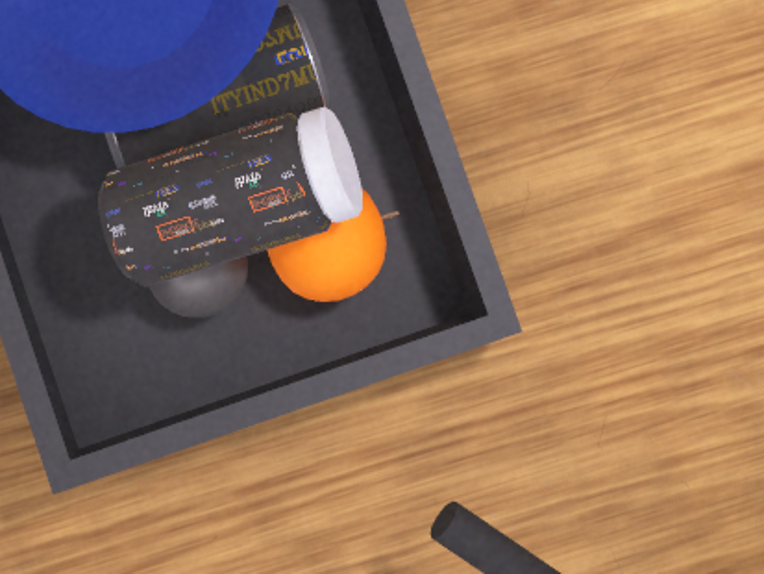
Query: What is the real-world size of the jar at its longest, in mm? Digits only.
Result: 133
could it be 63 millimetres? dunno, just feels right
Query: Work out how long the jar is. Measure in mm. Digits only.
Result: 133
